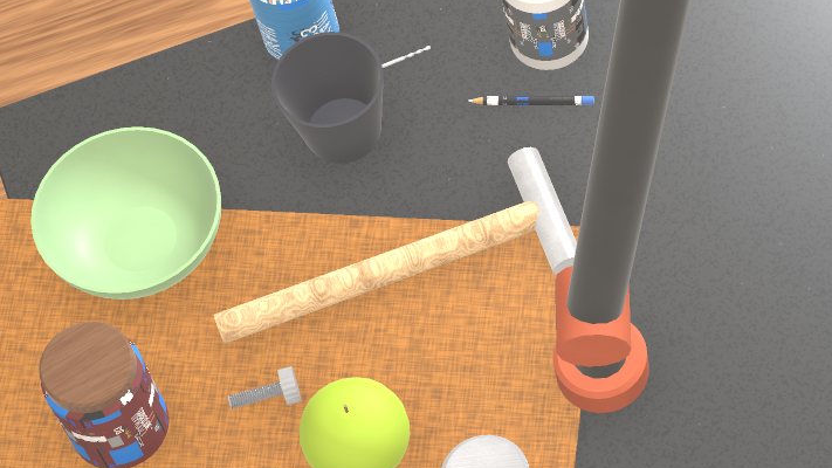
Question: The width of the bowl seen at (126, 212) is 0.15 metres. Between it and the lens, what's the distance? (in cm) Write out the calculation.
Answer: Physical size ~ 15.0 cm (as stated)
Edges: (62, 278), (194, 146)
Size in the image = sqrt((194 - 62)**2 + (278 - 146)**2) = 187 px
Focal length ~ 2810 px
Depth = focal length * physical size / size in the image = 2810 * 15.0 / 187 = 225.4 cm
